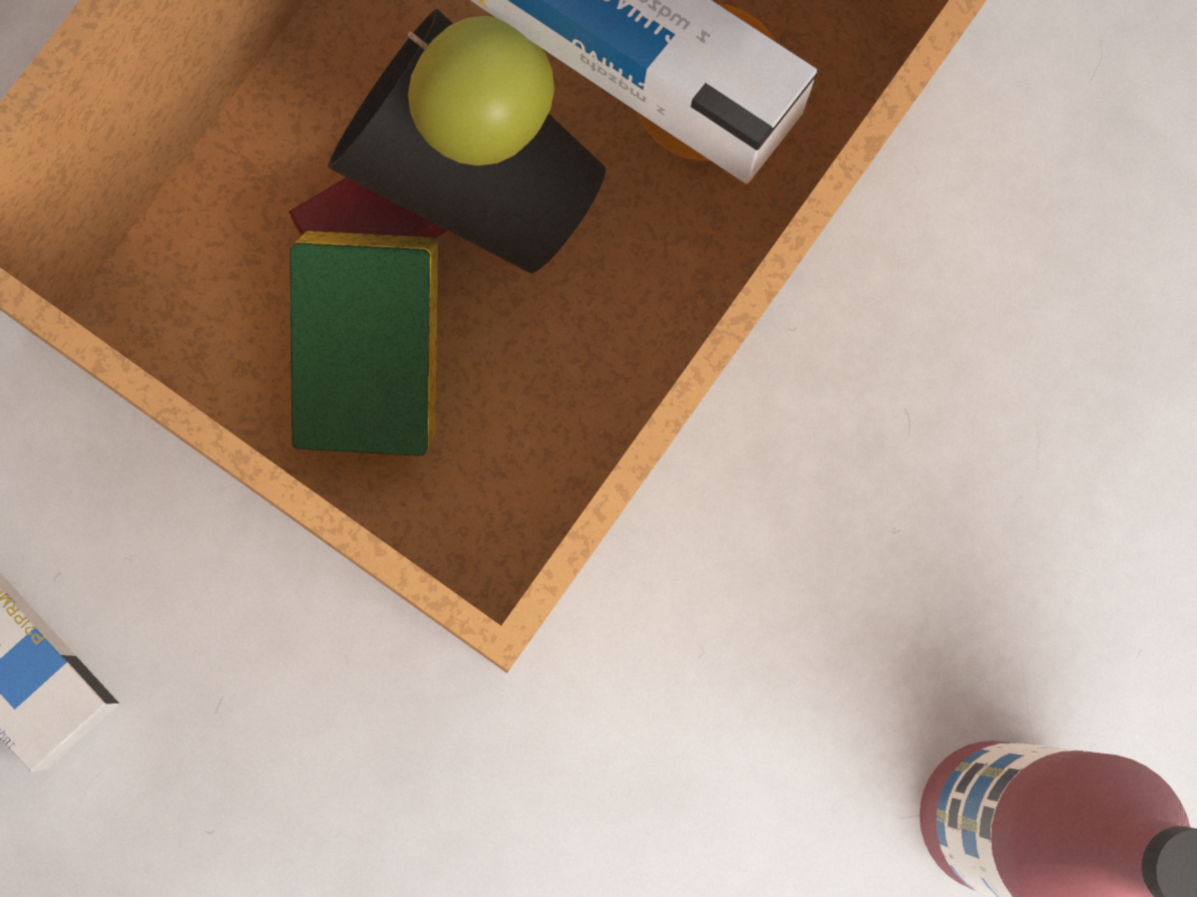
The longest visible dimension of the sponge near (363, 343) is 4 inches.
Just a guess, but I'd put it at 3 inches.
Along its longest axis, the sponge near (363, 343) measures 4 inches.
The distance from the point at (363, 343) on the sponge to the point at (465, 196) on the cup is 4 inches.
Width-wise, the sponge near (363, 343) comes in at 3 inches.
